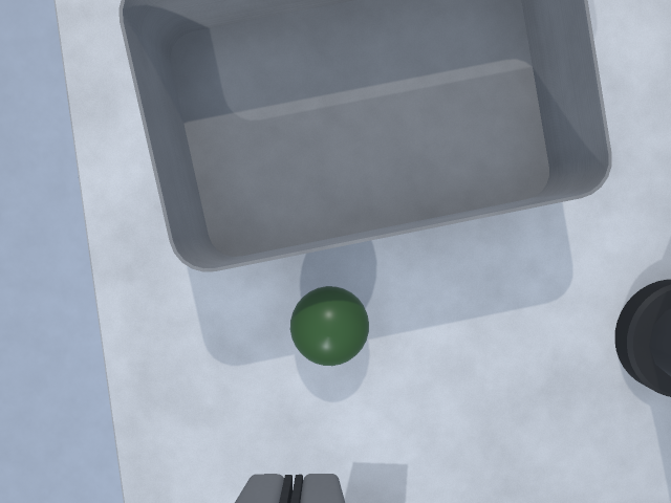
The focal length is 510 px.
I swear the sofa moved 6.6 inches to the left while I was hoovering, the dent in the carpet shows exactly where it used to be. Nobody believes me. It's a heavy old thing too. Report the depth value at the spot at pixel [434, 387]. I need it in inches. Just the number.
15.9
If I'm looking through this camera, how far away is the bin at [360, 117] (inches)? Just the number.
15.2
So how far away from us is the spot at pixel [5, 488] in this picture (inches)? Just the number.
48.3
